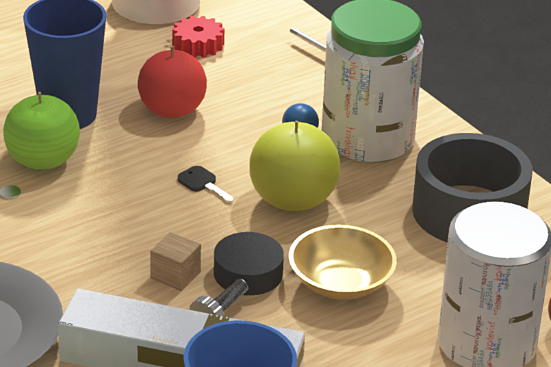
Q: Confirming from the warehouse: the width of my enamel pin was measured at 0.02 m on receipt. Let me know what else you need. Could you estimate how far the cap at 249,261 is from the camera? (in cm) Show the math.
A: Physical size ≈ 5.4 cm
Endpoints: (213, 263), (283, 263)
Size in pixels = 283 - 213 = 70 px
Focal length ≈ 1840 px
Depth = focal length * physical size / size in pixels = 1840 * 5.4 / 70 = 141.9 cm
